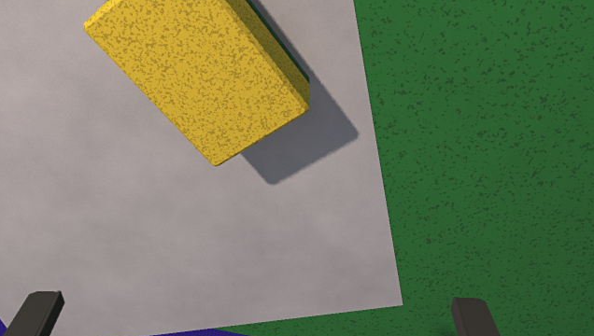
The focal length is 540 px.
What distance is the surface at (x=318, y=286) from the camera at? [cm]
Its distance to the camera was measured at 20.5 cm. 20.5 cm
